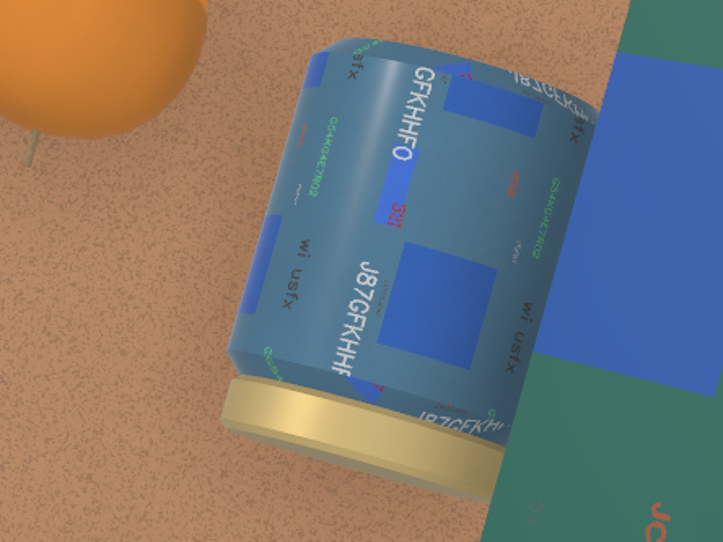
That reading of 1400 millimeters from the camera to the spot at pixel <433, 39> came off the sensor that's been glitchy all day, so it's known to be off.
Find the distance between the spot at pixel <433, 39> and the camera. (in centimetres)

106.1

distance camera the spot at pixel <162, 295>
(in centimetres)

105.6

